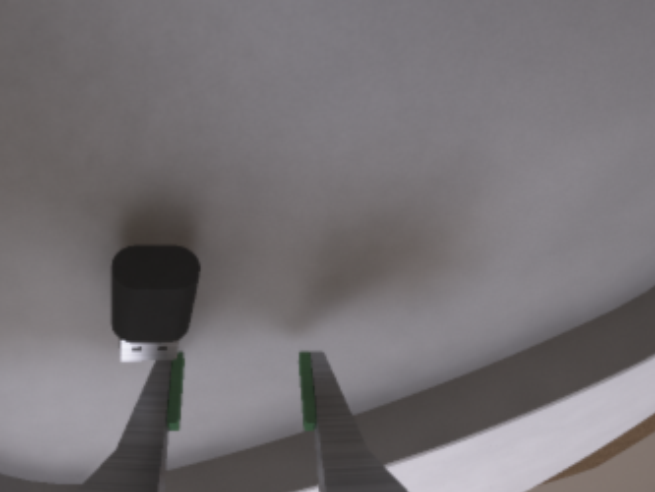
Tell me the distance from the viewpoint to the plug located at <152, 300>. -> Around 10 centimeters
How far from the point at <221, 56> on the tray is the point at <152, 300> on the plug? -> Around 5 centimeters
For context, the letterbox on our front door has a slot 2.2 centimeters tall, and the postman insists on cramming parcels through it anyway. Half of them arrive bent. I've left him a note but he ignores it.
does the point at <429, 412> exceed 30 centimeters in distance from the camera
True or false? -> False
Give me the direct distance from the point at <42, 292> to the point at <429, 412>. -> Around 13 centimeters
